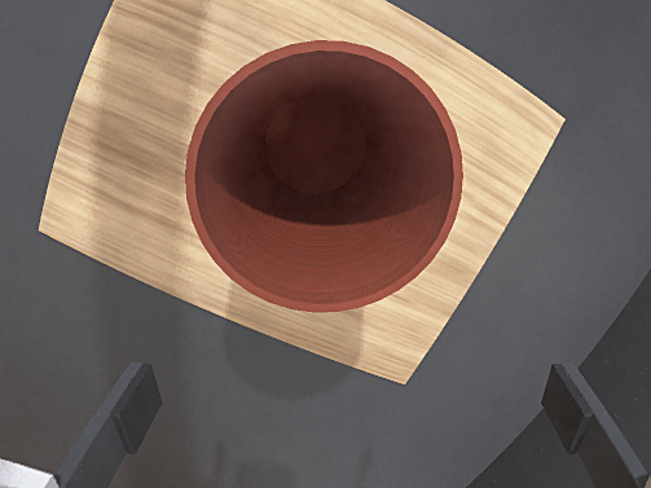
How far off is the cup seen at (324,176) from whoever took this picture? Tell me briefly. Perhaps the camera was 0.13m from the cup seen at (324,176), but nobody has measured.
Approximately 0.226m.

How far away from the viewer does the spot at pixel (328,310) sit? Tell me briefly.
0.137m, roughly.

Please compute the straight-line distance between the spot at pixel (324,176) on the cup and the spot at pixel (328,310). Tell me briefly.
Approximately 0.106m.

